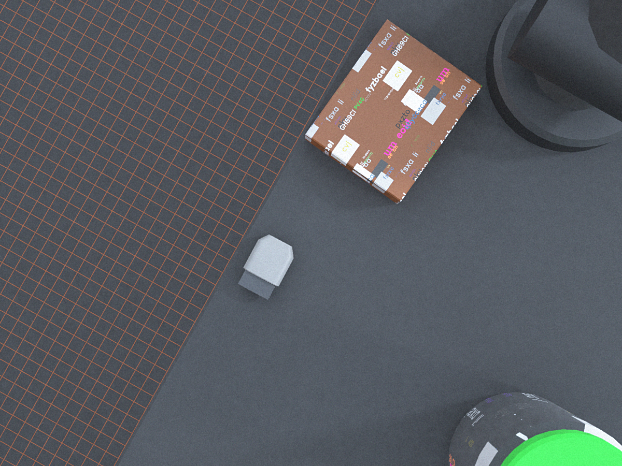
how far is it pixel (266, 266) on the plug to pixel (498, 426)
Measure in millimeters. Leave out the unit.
174

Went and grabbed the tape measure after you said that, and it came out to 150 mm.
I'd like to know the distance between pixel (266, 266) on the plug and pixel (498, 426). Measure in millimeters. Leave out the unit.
150

